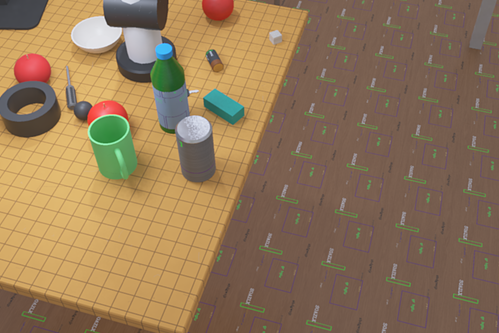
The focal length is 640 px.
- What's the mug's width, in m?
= 0.072
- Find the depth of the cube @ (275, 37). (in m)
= 1.465
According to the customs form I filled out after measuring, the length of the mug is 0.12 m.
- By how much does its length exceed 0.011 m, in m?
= 0.109
